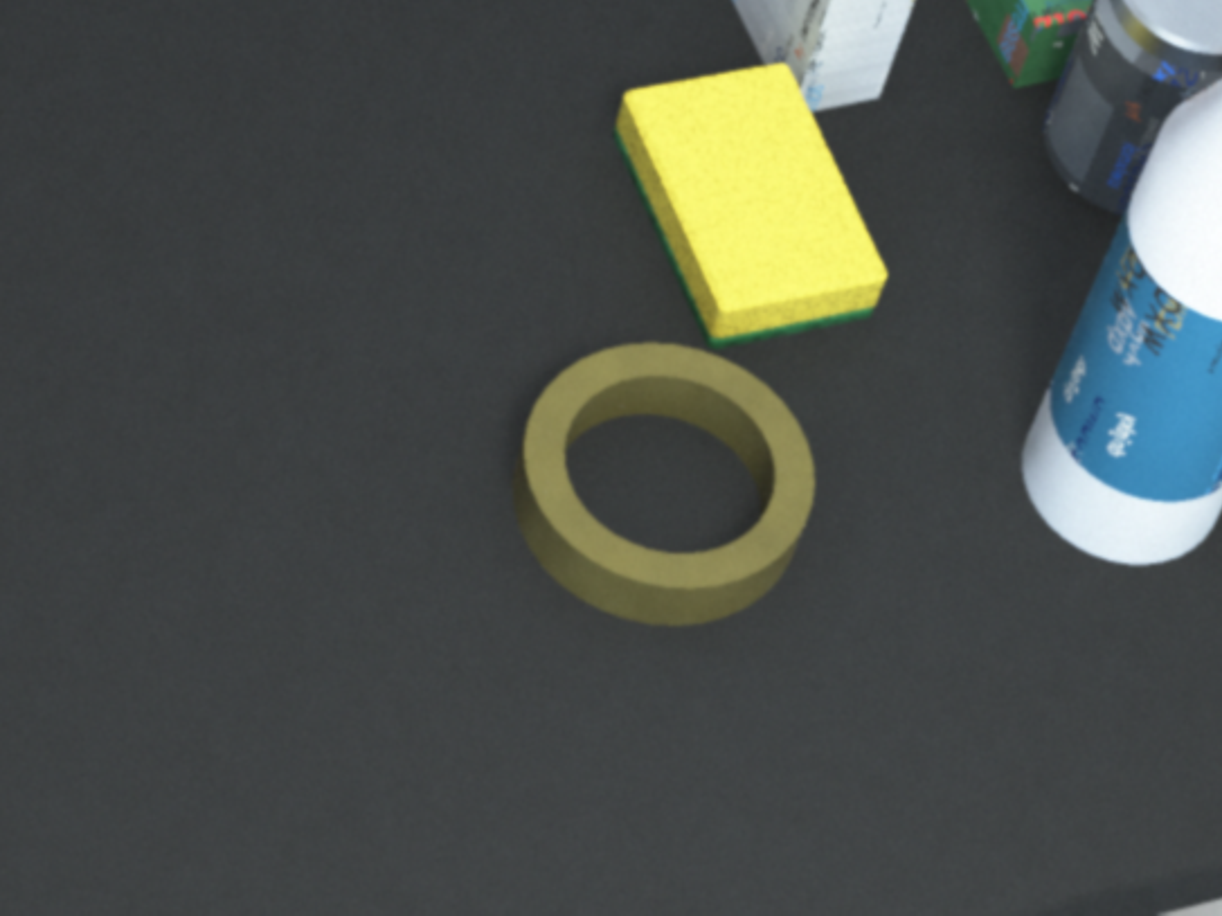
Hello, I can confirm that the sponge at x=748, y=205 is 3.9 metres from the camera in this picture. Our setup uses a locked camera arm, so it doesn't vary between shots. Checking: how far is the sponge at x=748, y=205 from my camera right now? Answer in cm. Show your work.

Distance from the camera ≈ 390.0 cm (your figure)
So the depth is 390.0 cm.
